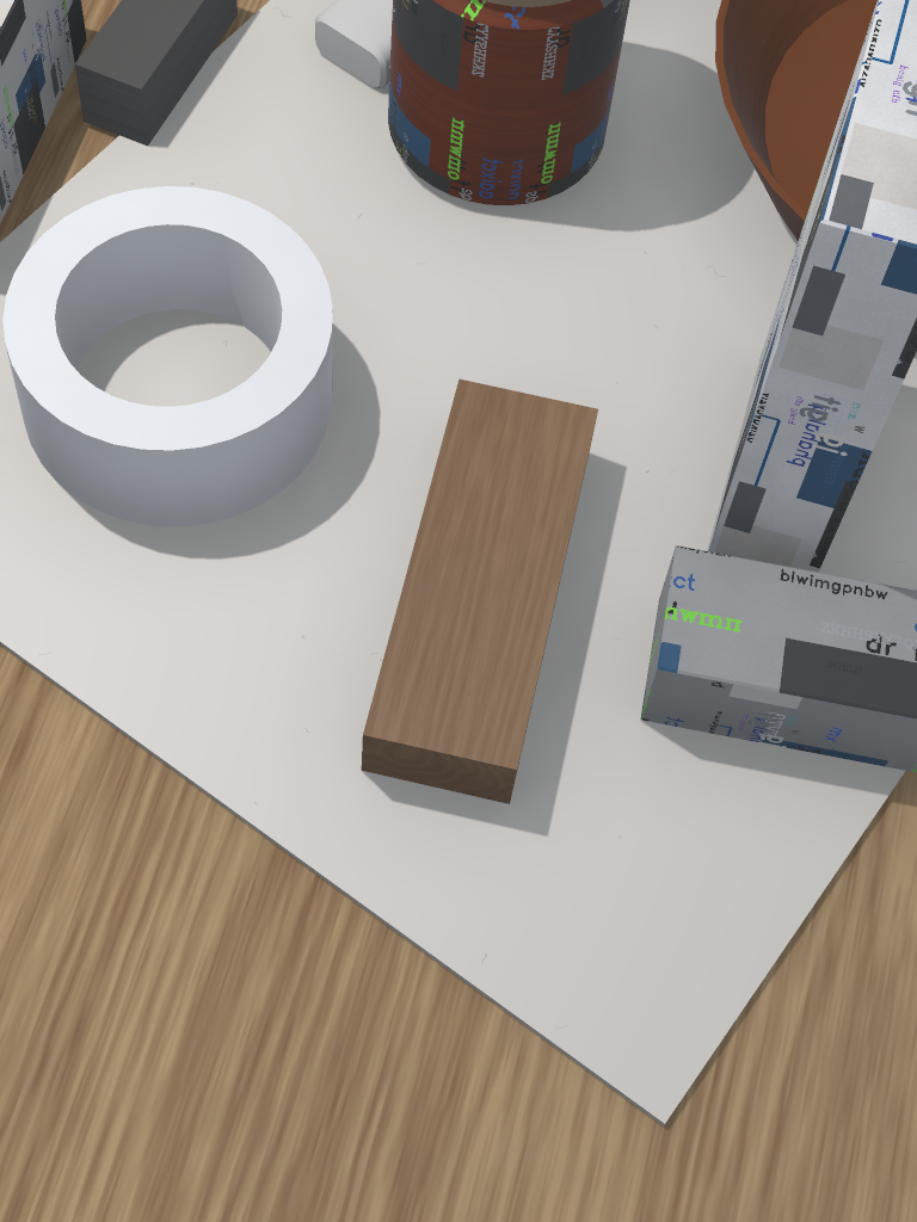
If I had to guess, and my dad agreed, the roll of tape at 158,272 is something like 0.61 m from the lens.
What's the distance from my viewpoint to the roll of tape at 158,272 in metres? Relative to the camera, the roll of tape at 158,272 sits at a depth of 0.708 m.
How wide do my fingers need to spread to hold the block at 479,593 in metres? The width of the block at 479,593 is 0.049 m.
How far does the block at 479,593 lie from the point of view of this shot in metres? Relative to the camera, the block at 479,593 sits at a depth of 0.647 m.
